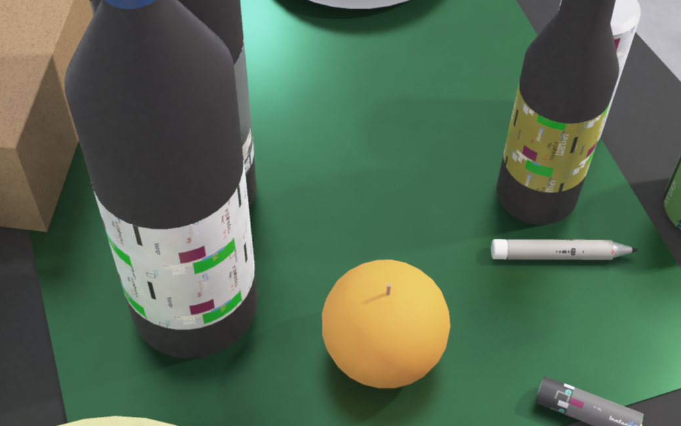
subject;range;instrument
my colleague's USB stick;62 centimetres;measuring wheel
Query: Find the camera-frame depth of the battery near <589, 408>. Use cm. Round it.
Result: 69 centimetres
